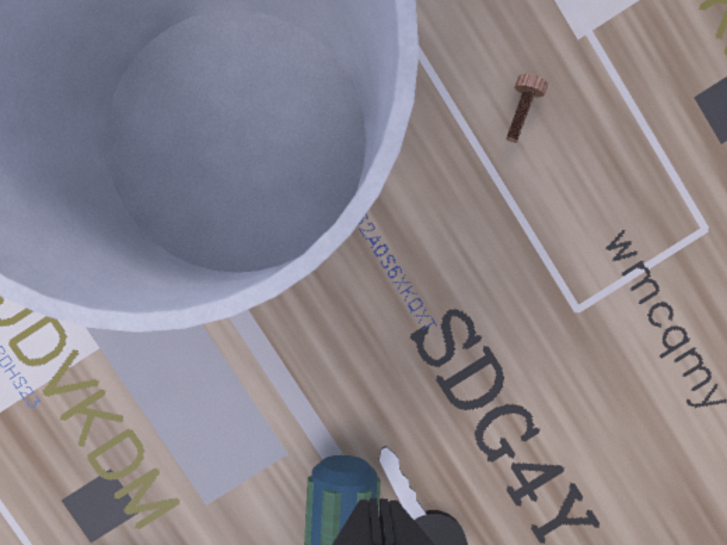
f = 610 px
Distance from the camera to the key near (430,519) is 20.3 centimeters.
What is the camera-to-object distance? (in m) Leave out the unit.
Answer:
0.203
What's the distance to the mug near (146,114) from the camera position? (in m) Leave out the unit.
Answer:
0.189
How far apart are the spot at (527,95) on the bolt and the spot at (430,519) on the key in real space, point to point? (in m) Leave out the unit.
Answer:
0.14
